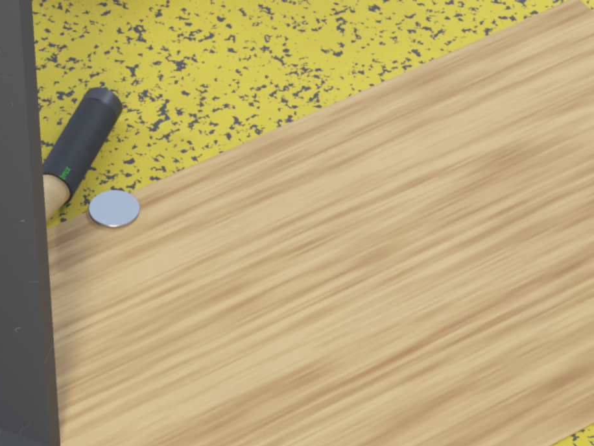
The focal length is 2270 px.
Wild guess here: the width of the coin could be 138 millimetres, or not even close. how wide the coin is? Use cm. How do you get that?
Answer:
Depth ~ 96.3 cm
Endpoints: (89, 209), (139, 209)
Apparent size = 139 - 89 = 50 px
Physical size = depth * apparent size / focal length = 96.3 * 50 / 2270 = 2.1 cm
